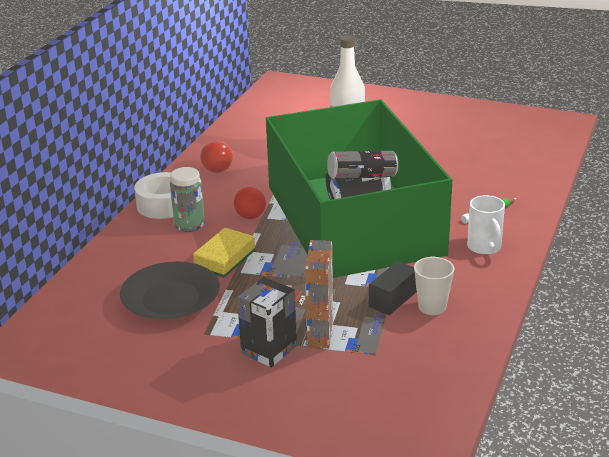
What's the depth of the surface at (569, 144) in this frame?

About 2.46 m

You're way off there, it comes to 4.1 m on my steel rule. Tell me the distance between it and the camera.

4.1 m

